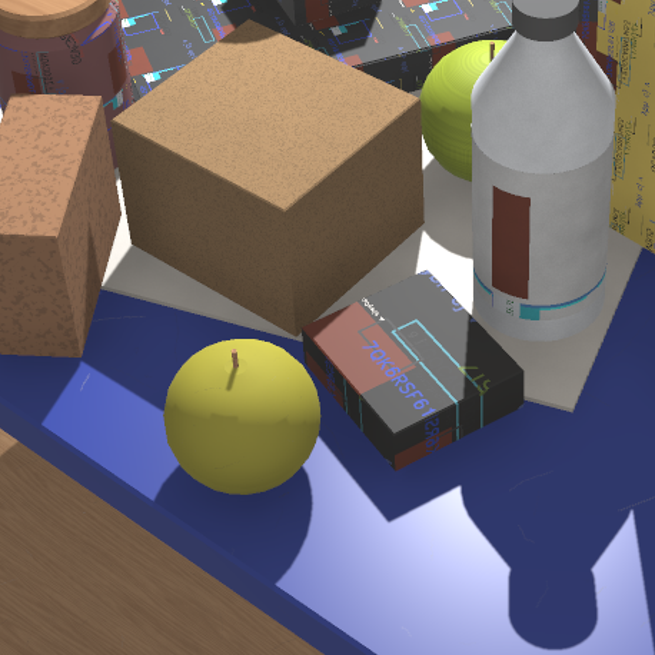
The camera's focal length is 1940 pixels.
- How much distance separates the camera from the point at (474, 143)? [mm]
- 915 mm
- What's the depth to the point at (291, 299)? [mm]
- 966 mm
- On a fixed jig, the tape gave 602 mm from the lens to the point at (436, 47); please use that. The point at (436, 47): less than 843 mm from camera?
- Yes
